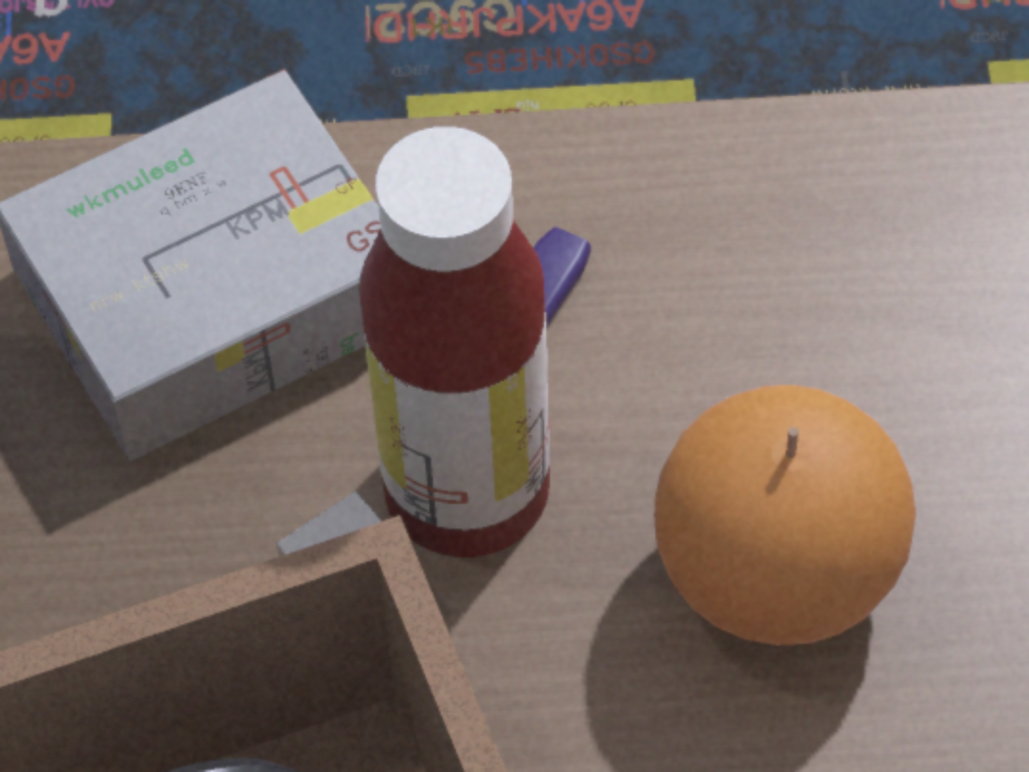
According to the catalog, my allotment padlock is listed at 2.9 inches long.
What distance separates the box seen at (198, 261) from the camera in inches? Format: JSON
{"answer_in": 30.7}
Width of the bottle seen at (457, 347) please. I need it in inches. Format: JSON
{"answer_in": 1.7}
